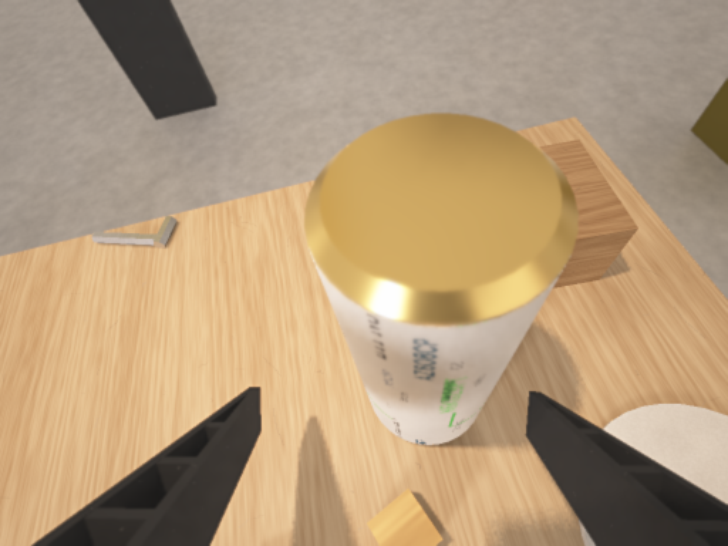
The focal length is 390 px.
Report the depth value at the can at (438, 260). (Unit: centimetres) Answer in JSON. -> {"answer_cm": 6.6}
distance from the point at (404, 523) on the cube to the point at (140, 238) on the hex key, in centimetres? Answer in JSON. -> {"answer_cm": 22.2}
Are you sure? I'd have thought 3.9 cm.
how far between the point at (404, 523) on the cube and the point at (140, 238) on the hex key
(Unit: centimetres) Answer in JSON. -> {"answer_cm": 22.2}
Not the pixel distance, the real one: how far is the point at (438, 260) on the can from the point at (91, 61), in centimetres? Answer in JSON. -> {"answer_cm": 283.8}
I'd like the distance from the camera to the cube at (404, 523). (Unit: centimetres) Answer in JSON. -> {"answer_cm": 14.3}
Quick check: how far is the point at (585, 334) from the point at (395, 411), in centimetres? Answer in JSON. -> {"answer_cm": 11.7}
